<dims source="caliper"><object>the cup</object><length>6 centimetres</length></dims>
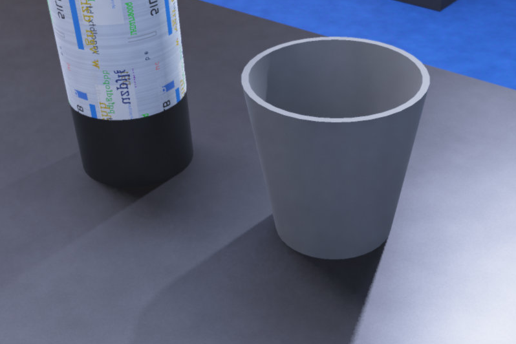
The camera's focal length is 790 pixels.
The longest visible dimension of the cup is 6 centimetres.
